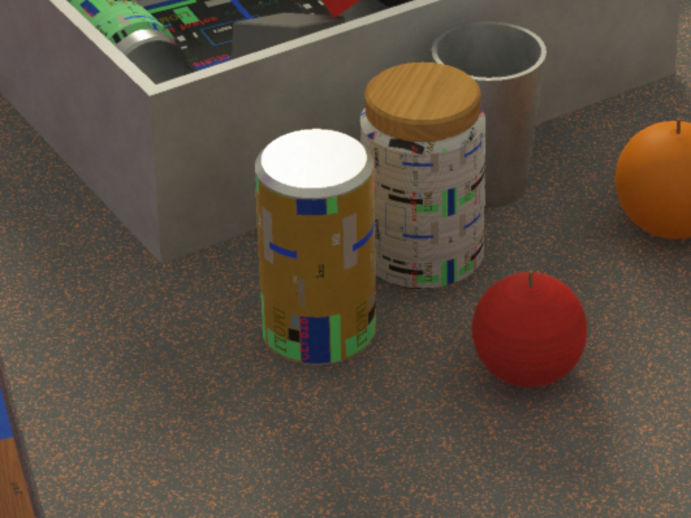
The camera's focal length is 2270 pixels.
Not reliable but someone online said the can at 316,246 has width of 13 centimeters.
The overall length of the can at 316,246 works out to 13 centimeters.
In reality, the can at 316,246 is 6 centimeters wide.
